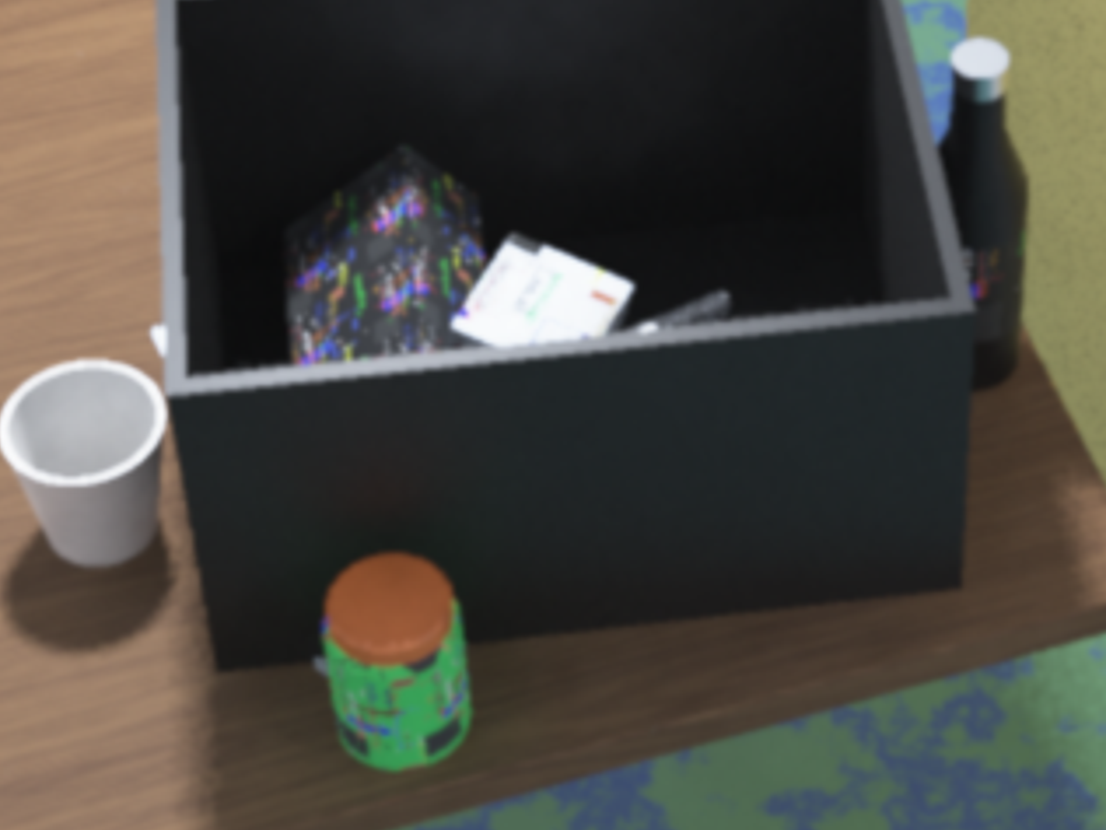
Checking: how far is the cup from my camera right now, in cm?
204 centimetres

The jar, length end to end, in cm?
11 centimetres

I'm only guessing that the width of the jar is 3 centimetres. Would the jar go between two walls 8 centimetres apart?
yep

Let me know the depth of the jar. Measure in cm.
186 centimetres

